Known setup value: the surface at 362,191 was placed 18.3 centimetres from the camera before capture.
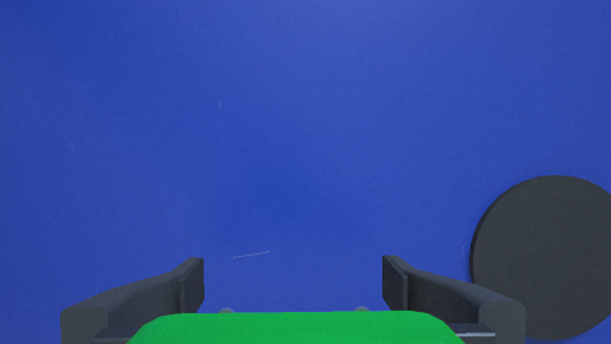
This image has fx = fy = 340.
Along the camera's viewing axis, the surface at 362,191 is 18.3 centimetres out.
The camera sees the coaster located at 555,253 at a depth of 18.8 centimetres.
